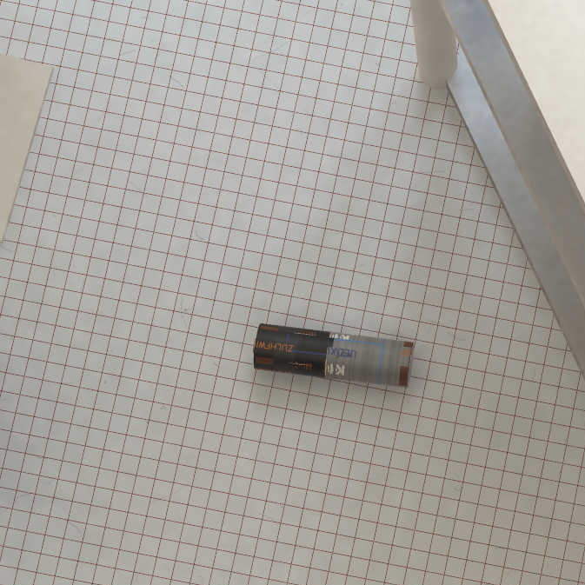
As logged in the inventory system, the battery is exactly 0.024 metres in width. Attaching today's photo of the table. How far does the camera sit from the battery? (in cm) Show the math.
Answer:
Physical size = 2.4 cm (as stated)
Endpoints: (330, 377), (335, 332)
Size in the image = sqrt((335 - 330)**2 + (377 - 332)**2) = 45 px
Focal length ~ 2400 px
Distance = focal length * physical size / size in the image = 2400 * 2.4 / 45 = 128.0 cm
